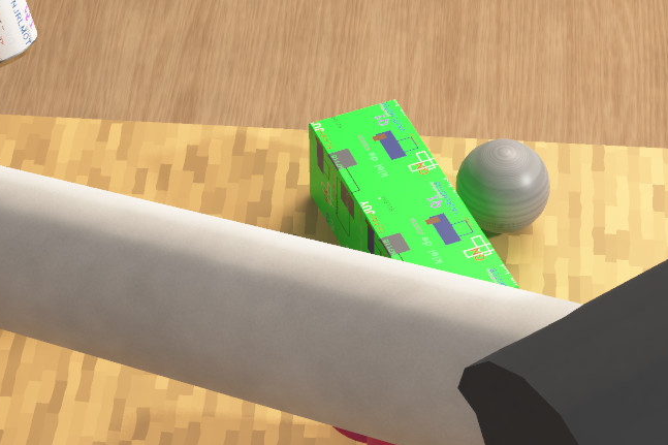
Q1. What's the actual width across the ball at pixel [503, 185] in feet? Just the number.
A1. 0.2

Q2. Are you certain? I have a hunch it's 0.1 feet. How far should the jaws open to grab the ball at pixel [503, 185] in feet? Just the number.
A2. 0.2

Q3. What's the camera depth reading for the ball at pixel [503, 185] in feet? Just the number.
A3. 5

